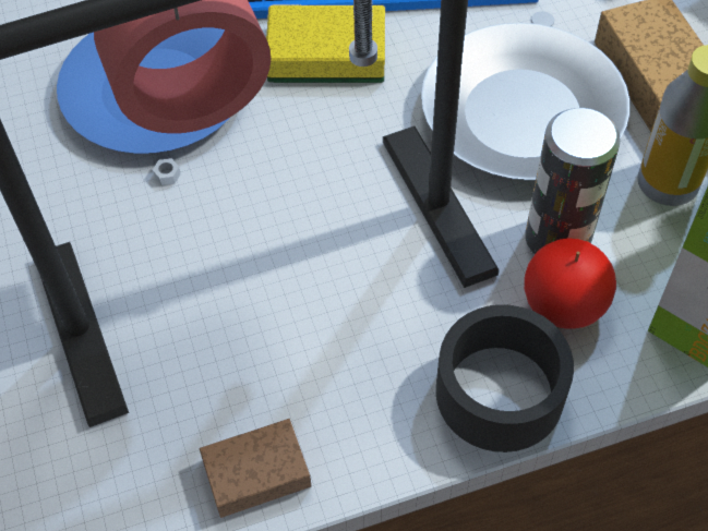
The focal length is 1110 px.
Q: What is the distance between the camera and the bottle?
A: Around 83.4 centimetres
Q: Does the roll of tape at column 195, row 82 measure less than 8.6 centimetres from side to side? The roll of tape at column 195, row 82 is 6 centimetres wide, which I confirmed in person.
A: Yep
